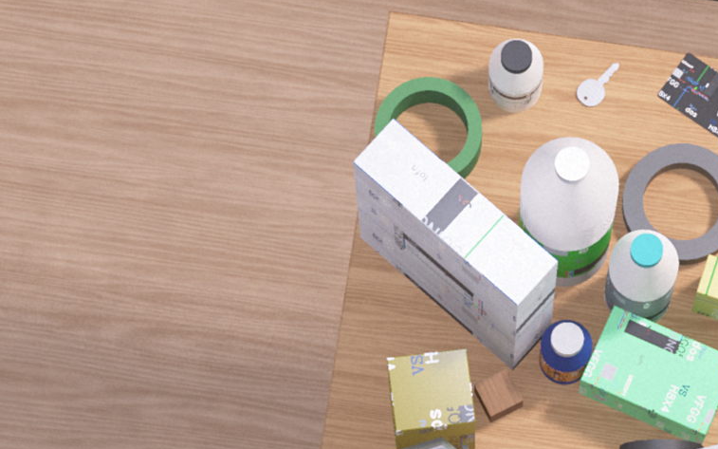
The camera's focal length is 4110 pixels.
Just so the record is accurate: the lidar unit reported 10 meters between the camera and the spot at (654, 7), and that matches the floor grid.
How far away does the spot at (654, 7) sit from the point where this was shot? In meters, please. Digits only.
10
